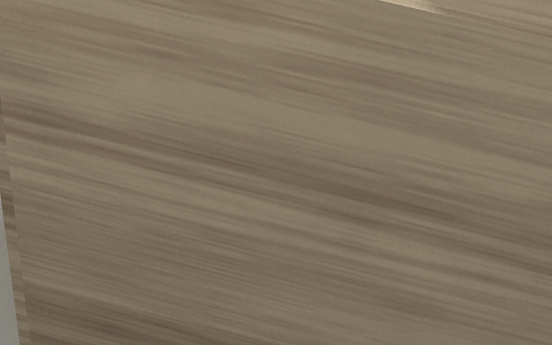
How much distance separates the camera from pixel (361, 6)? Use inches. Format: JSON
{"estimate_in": 29.5}
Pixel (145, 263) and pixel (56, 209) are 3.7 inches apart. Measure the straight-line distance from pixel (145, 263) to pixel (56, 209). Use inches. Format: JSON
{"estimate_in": 3.7}
